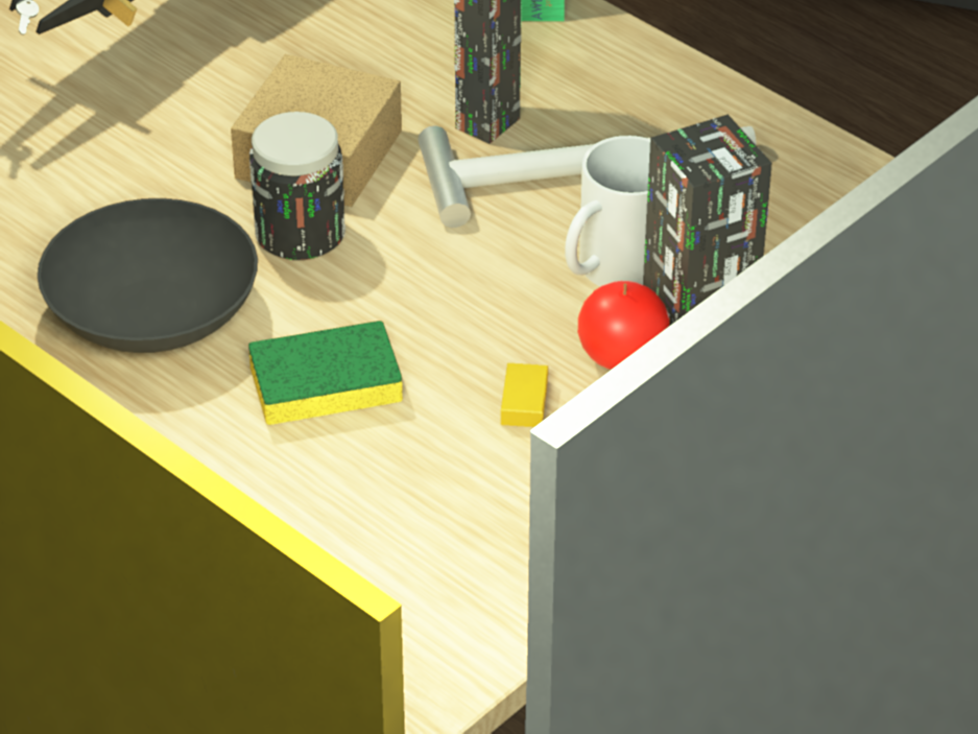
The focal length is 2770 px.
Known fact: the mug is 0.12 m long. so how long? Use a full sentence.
The true length of the mug, not its pixel size, is 0.12 m.
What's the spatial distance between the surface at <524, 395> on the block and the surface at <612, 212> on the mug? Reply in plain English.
Straight-line distance, the surface at <524, 395> on the block to the surface at <612, 212> on the mug: 0.17 m.
